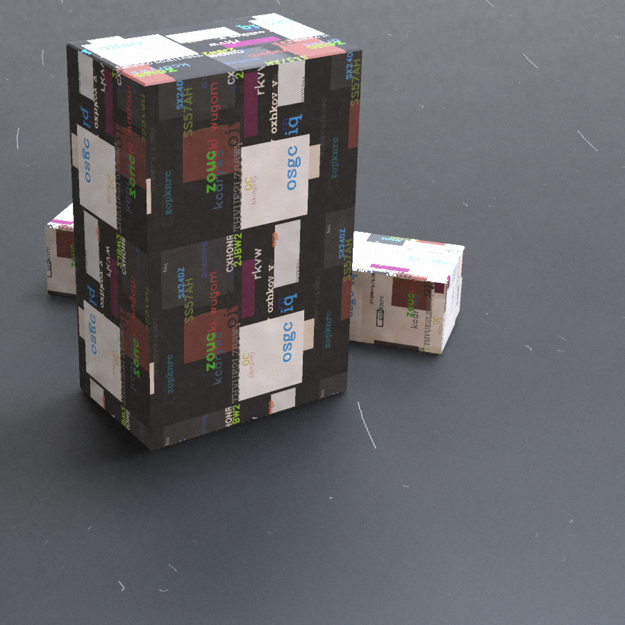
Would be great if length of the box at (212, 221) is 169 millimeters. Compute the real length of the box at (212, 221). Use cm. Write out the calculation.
Distance from the camera ~ 65.1 cm
Edges: (213, 22), (229, 426)
Apparent size = sqrt((229 - 213)**2 + (426 - 22)**2) = 404 px
Focal length ~ 1520 px
True size = distance from the camera * apparent size / focal length = 65.1 * 404 / 1520 = 17.3 cm
